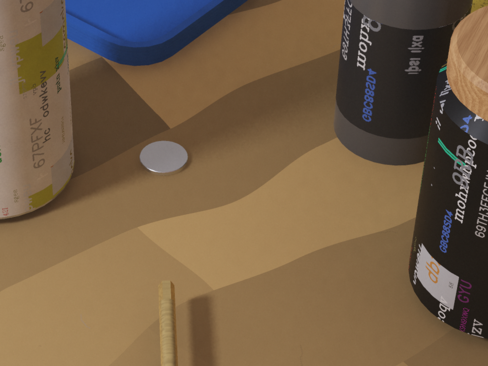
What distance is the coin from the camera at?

about 64 cm

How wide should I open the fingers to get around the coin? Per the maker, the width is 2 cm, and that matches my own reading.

2 cm

